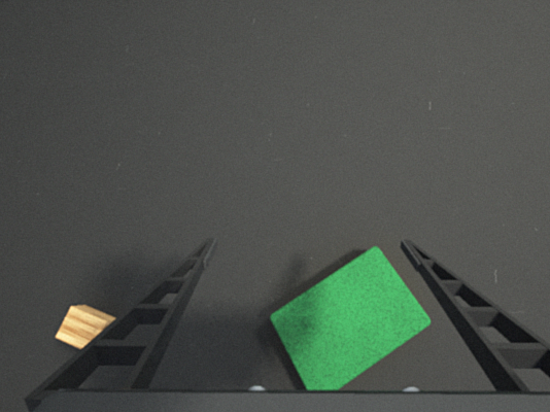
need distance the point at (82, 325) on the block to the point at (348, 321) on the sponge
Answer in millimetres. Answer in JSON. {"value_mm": 237}
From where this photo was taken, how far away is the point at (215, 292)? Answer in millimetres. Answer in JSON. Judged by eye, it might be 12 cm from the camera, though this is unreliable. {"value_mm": 281}
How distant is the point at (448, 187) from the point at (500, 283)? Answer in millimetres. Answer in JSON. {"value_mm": 93}
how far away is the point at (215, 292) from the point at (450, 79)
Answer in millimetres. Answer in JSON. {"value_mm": 339}
